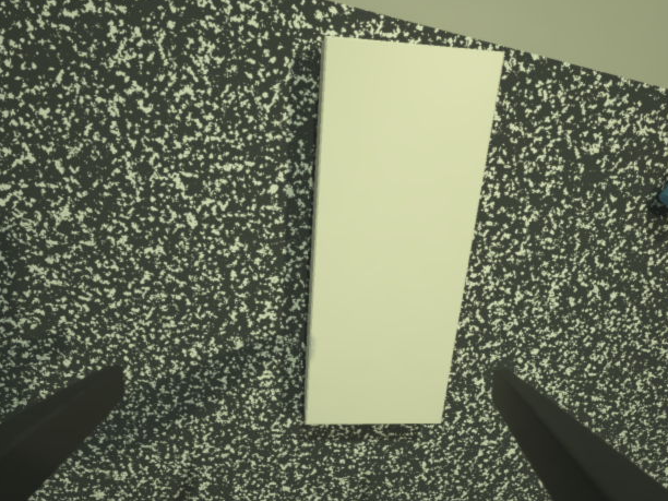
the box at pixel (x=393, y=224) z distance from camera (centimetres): 19
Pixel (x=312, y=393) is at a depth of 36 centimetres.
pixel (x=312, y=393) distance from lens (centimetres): 36
